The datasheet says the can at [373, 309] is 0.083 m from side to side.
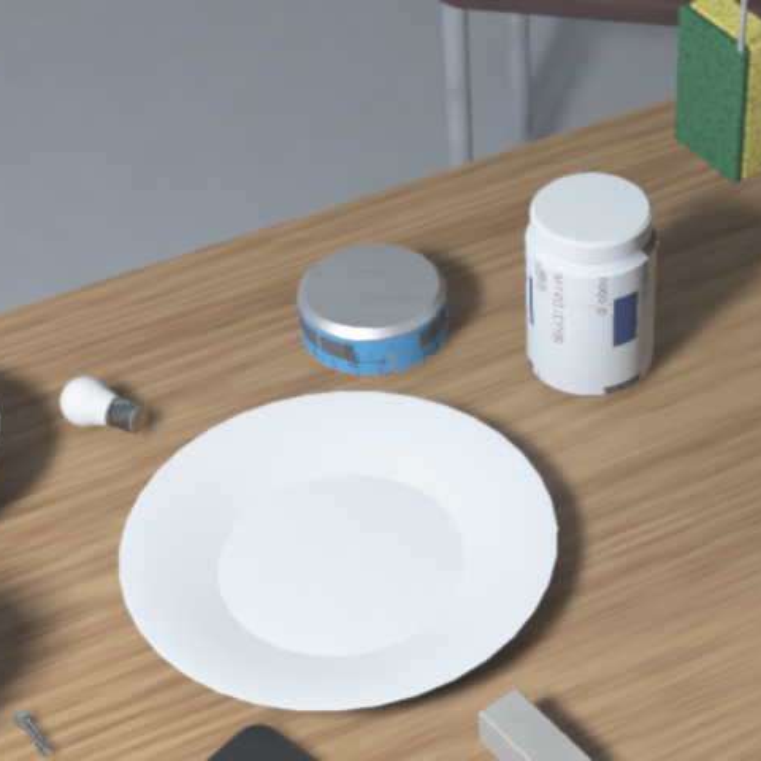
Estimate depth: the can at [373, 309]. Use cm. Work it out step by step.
True size = 8.3 cm (as stated)
Endpoints: (298, 309), (446, 309)
Apparent size = 446 - 298 = 148 px
Focal length ~ 1980 px
Depth = focal length * true size / apparent size = 1980 * 8.3 / 148 = 111.0 cm
